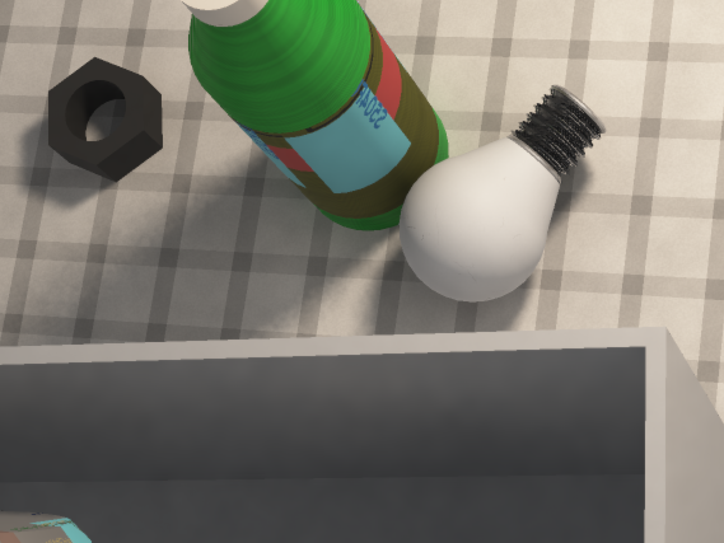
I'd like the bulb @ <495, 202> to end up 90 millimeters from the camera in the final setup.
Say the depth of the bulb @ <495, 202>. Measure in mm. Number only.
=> 775
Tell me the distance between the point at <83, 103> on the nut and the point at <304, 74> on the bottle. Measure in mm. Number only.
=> 183
